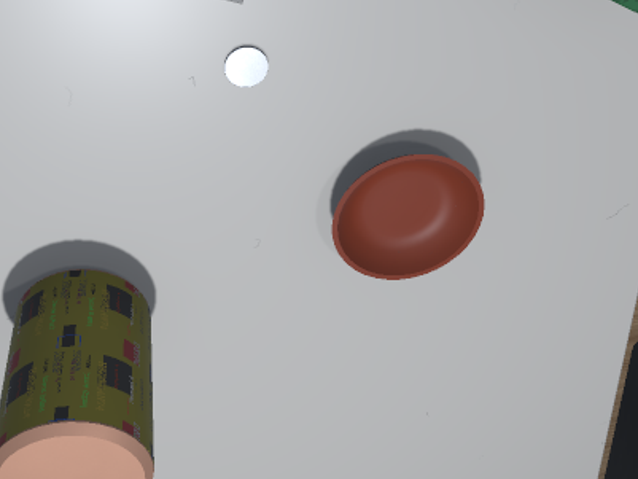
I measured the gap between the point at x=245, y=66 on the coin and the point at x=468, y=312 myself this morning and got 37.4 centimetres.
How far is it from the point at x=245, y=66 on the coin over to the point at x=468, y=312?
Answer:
37.4 centimetres
